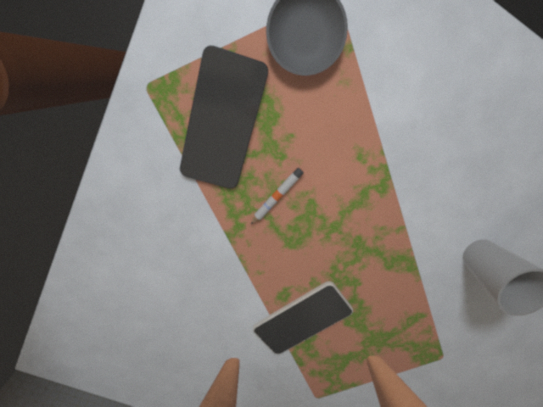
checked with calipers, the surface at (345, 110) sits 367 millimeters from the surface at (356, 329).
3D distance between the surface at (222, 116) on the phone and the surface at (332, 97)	139 millimeters
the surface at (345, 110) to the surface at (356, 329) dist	367 millimeters
